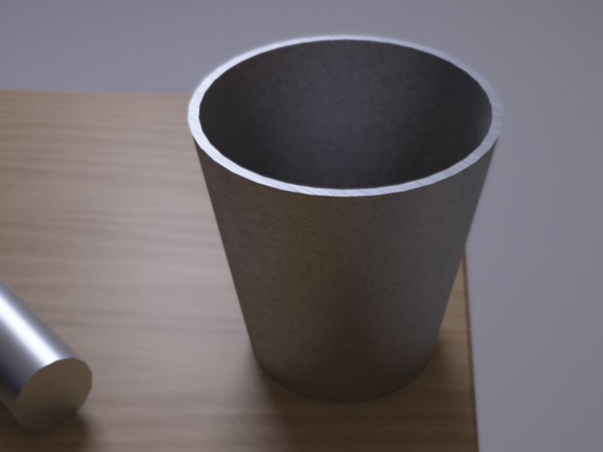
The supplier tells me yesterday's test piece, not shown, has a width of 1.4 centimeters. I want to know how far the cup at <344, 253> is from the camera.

The depth of the cup at <344, 253> is 26.7 centimeters.

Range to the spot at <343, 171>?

The distance from the camera to the spot at <343, 171> is 34.5 centimeters.

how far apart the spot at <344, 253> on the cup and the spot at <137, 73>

The straight-line distance between the spot at <344, 253> on the cup and the spot at <137, 73> is 218.7 centimeters.

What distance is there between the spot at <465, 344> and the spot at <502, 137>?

Measured in 3D, the distance from the spot at <465, 344> to the spot at <502, 137> is 184.2 centimeters.

